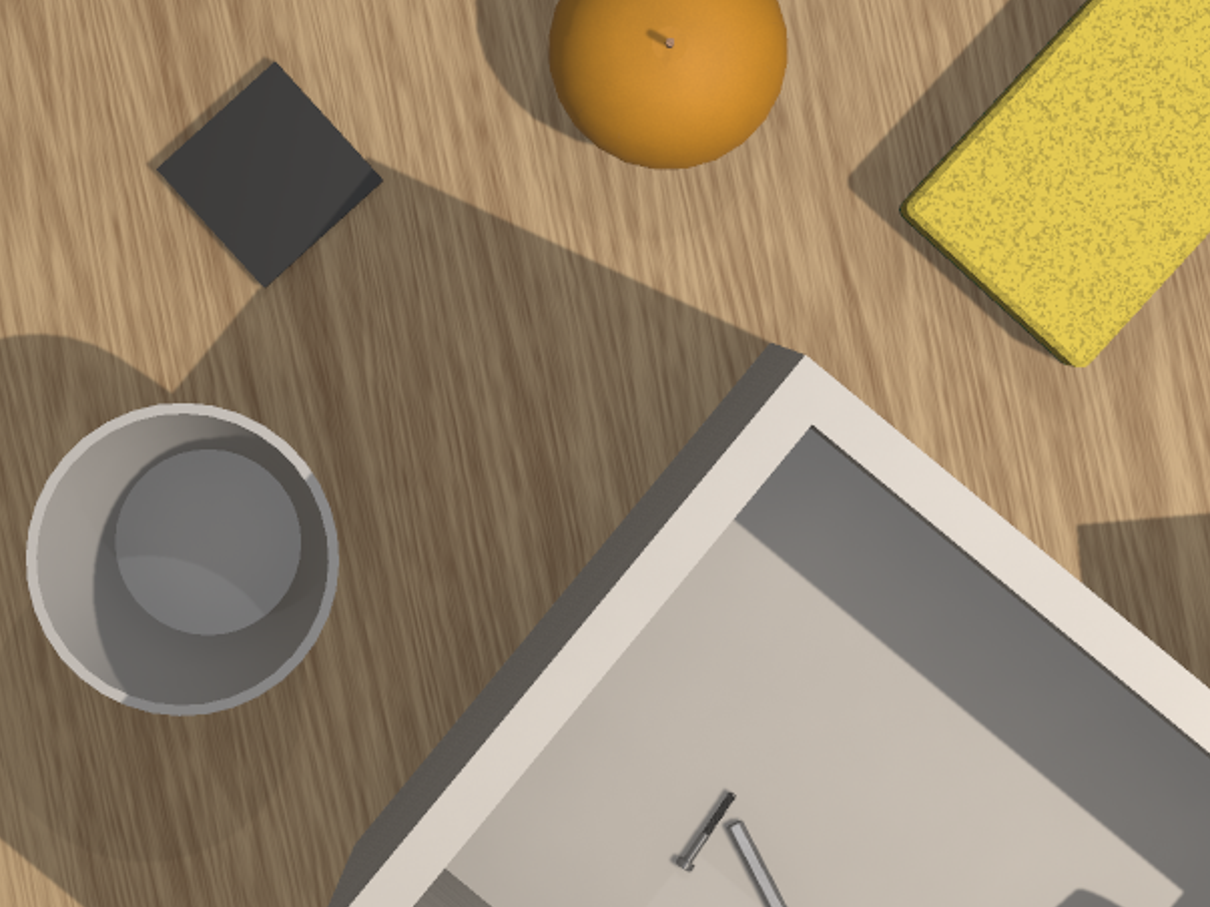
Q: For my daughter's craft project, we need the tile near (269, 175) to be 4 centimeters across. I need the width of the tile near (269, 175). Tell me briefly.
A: The true width of the tile near (269, 175) is 5 centimeters.
